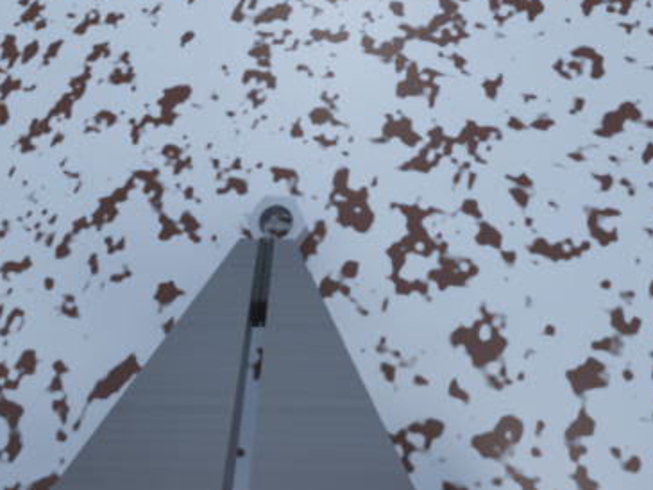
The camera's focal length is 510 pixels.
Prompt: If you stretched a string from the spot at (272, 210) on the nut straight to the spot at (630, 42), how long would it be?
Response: Approximately 12.9 centimeters

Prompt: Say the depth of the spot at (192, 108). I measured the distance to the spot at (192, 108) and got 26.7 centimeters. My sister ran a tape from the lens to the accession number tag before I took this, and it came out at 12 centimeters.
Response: 26.7 centimeters

